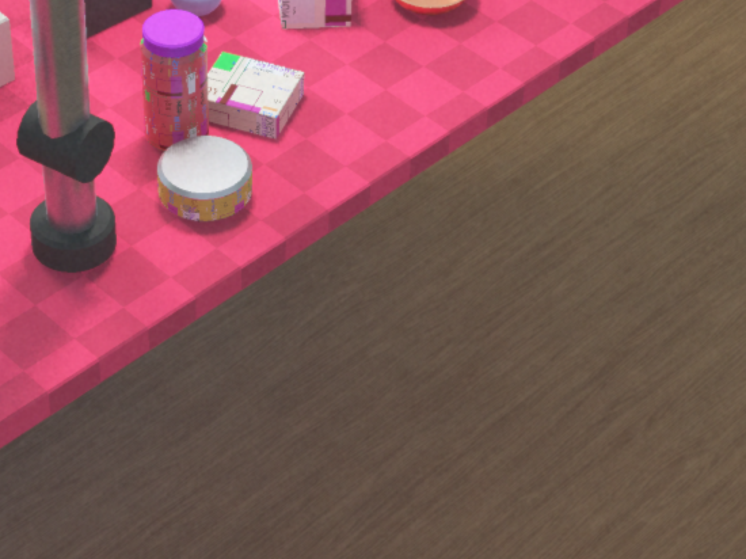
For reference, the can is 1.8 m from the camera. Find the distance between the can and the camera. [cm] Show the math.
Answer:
Depth = 180.0 cm (given)
There's nothing to calculate: the depth is 180.0 cm.
